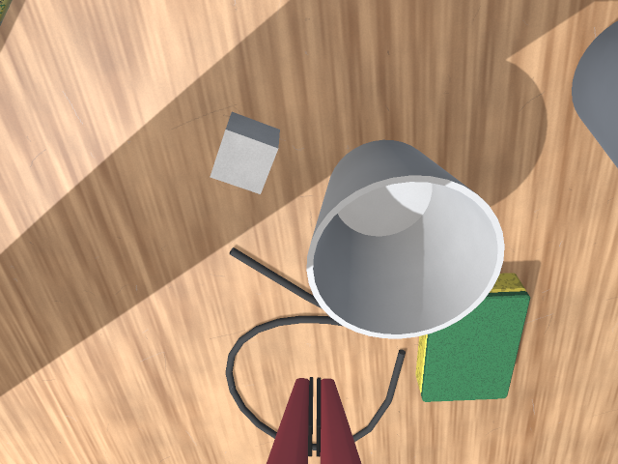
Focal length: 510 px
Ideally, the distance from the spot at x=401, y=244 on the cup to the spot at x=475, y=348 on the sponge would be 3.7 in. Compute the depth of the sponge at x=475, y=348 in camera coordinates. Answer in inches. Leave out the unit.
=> 13.2
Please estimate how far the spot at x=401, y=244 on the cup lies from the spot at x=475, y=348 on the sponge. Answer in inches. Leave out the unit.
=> 3.6
